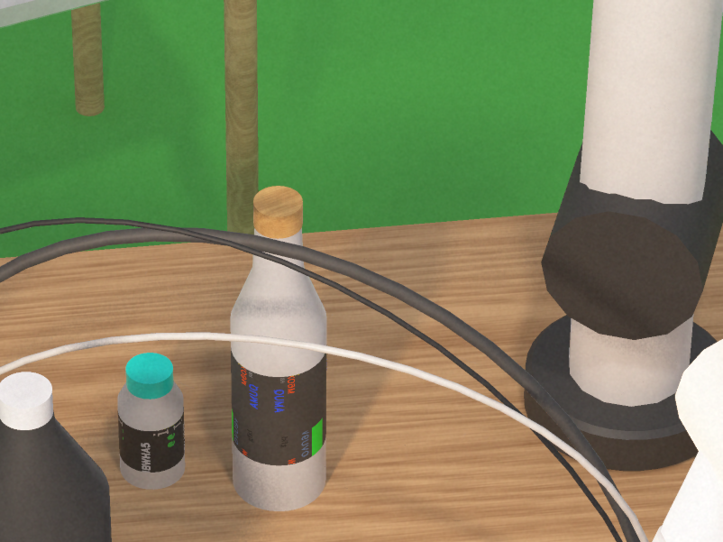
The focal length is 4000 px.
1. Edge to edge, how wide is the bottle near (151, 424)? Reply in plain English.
Maybe 0.04 m.
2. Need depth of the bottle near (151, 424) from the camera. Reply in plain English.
Approximately 2.54 m.
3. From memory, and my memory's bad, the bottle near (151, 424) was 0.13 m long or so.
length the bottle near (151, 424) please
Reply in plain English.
Roughly 0.09 m.
